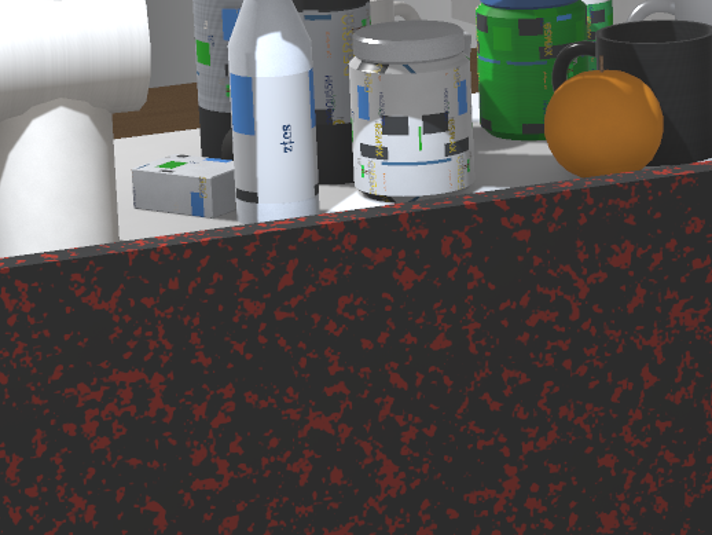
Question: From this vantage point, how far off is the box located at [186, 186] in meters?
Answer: Roughly 2.39 meters

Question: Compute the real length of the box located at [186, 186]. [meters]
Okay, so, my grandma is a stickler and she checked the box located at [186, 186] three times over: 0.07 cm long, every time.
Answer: Roughly 0.07 meters. The 0.07 cm figure must have the wrong number or unit.

